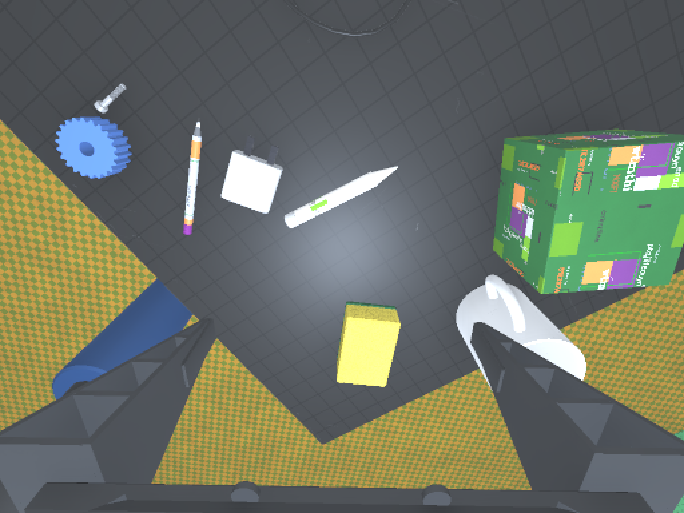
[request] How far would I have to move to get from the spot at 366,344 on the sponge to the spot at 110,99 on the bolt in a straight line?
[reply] 0.332 m
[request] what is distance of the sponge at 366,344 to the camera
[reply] 0.374 m
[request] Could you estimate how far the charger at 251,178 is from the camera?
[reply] 0.319 m
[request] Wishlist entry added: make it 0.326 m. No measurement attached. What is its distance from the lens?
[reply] 0.319 m
